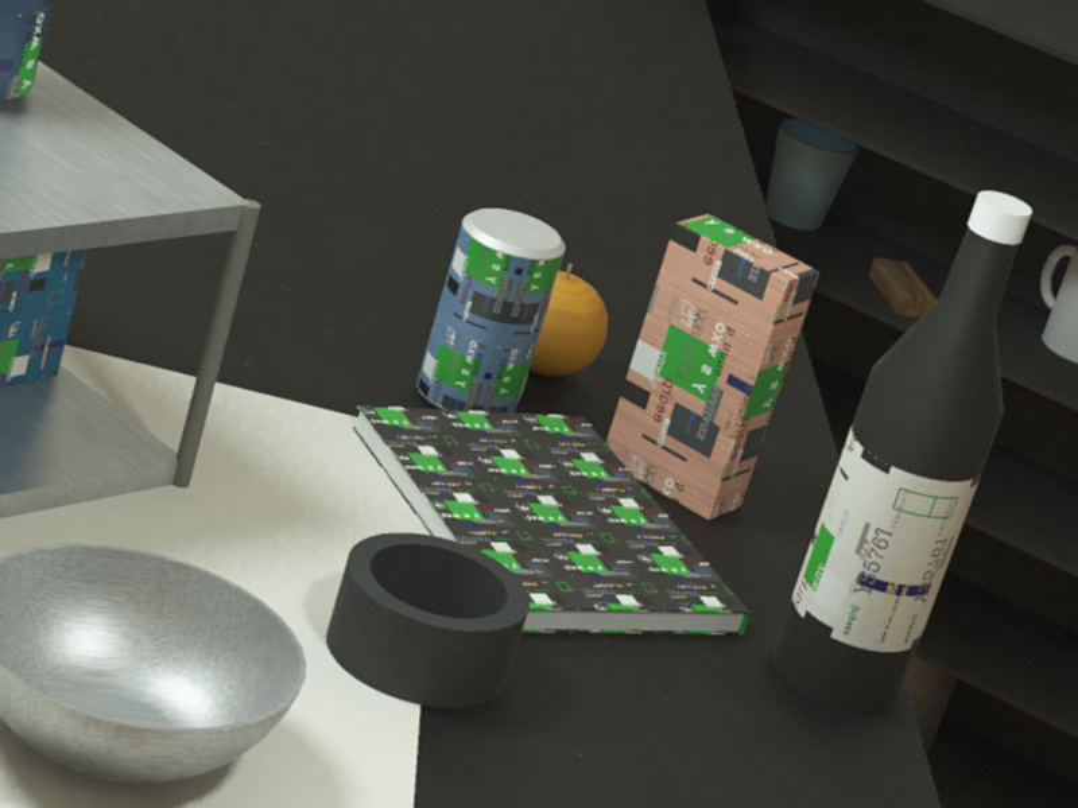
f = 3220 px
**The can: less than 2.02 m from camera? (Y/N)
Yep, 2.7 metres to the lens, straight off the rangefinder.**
N

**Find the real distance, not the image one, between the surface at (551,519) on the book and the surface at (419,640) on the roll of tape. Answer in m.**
0.32 m

